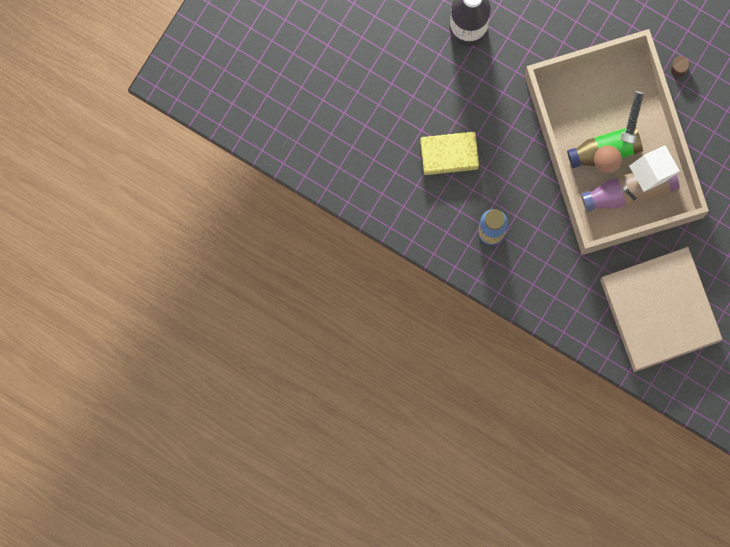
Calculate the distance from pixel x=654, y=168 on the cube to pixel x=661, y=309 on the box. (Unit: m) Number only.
0.22
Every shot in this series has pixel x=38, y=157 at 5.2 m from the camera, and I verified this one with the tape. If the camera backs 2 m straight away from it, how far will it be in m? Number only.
7.2
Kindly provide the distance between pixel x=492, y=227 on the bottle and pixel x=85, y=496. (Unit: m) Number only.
1.09
